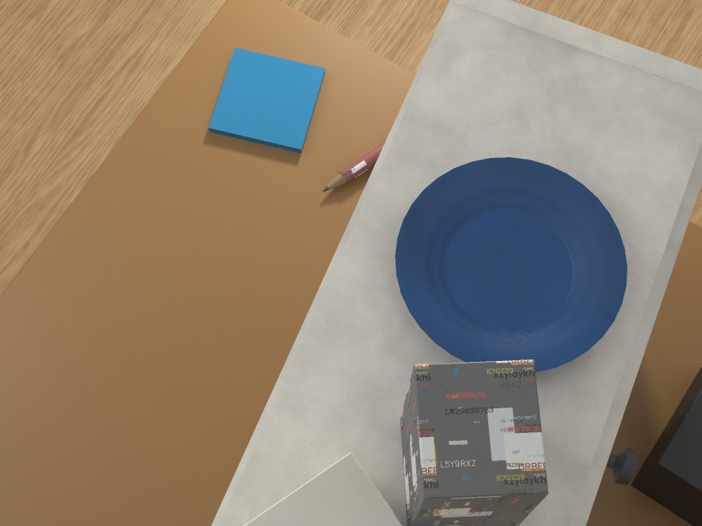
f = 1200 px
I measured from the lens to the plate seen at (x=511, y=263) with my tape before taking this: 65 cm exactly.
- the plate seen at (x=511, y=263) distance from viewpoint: 65 cm
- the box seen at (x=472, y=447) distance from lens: 51 cm
